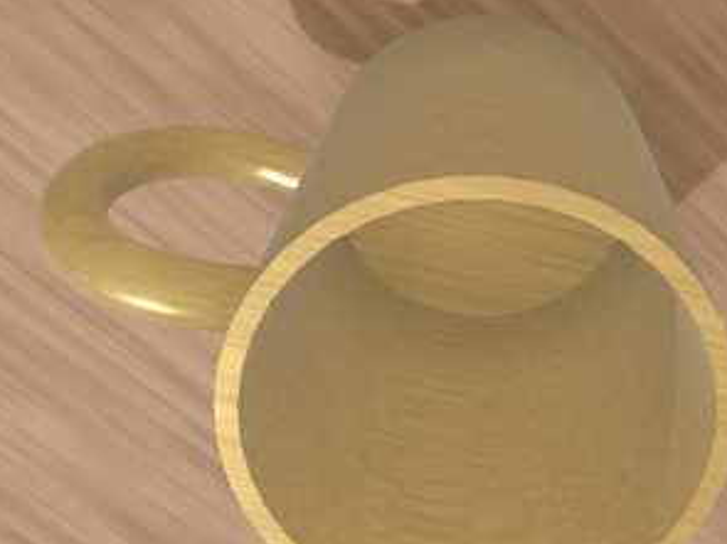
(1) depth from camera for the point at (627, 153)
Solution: I'd say 0.169 meters.
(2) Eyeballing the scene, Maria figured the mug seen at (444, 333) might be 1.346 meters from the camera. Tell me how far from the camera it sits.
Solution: Around 0.242 meters.
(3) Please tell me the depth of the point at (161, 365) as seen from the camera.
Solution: The camera is 0.269 meters from the point at (161, 365).
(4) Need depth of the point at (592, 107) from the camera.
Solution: It's roughly 0.183 meters from the lens.
